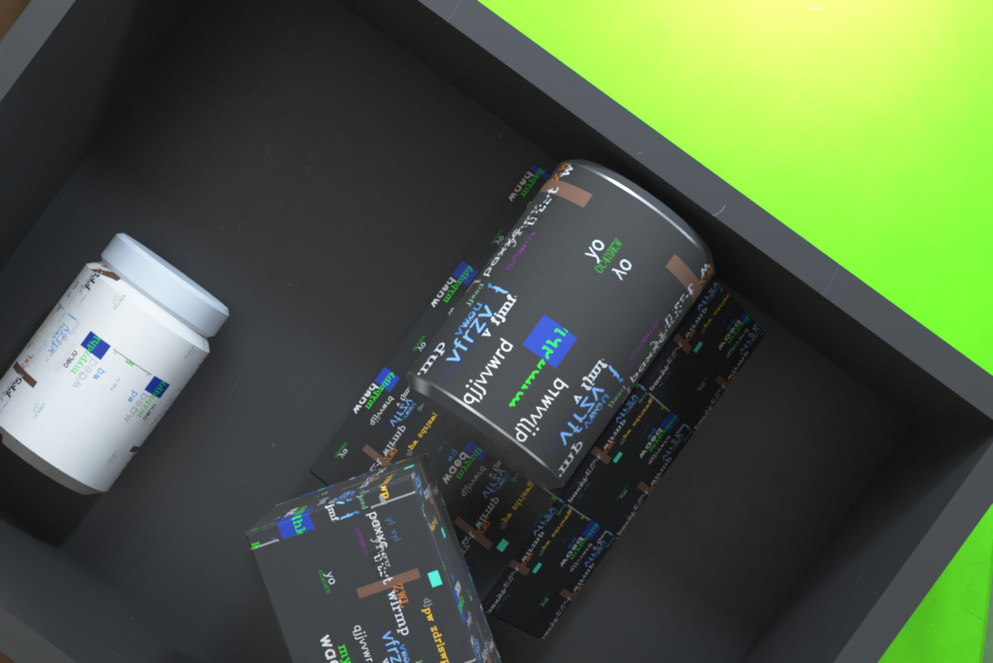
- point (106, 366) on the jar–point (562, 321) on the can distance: 21.7 cm.
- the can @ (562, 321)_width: 7.2 cm.
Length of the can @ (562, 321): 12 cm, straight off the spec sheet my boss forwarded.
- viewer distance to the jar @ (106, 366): 90.6 cm.
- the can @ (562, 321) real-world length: 12 cm.
